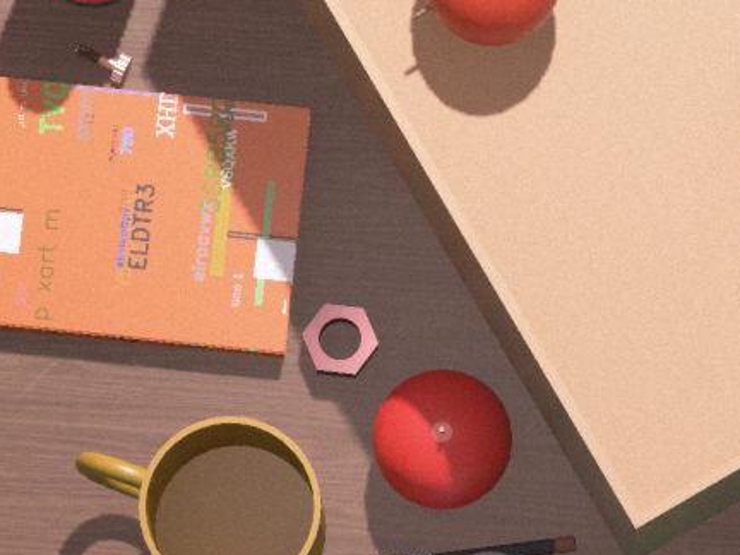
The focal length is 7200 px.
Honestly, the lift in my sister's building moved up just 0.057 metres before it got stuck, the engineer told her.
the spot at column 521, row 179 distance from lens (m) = 3.5
